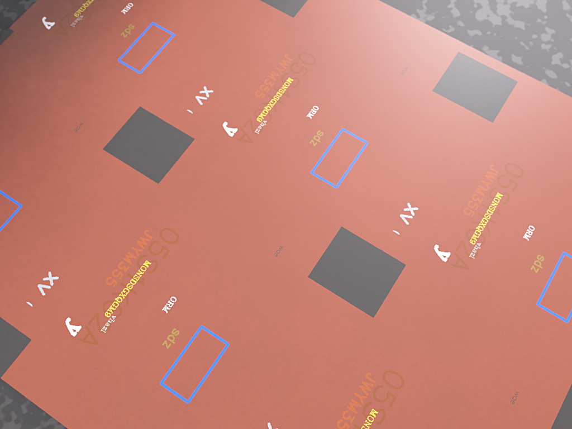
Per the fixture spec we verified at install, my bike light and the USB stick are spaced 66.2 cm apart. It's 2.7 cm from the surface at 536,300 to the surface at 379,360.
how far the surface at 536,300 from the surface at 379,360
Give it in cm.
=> It's 2.7 cm.
